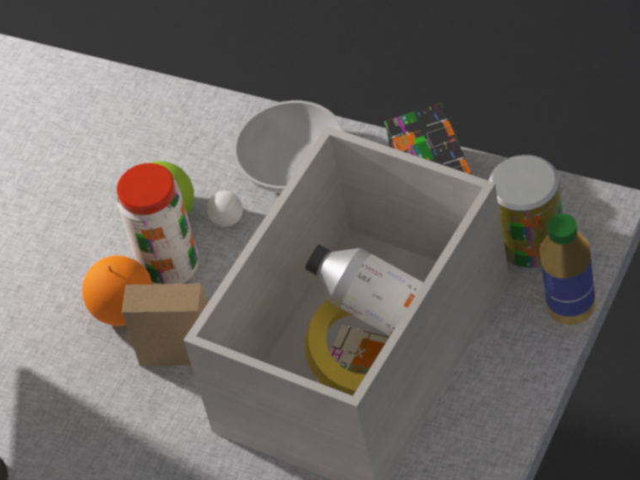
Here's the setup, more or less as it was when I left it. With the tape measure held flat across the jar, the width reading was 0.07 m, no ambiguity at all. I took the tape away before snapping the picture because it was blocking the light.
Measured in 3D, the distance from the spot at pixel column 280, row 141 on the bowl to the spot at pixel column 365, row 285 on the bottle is 0.38 m.
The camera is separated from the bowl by 3.38 m.
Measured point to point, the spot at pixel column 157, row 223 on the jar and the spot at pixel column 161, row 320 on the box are 0.11 m apart.
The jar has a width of 0.07 m.
